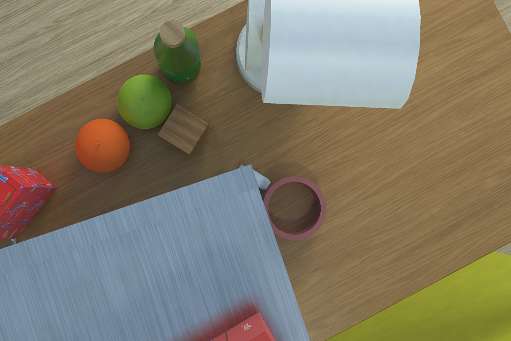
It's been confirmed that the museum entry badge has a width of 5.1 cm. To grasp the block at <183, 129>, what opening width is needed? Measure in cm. 5.6 cm
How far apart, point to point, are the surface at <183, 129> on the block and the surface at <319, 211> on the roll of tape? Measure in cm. 23 cm
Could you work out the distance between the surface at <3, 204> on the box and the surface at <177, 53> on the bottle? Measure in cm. 28.8 cm
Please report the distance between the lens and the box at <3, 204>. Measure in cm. 90.6 cm
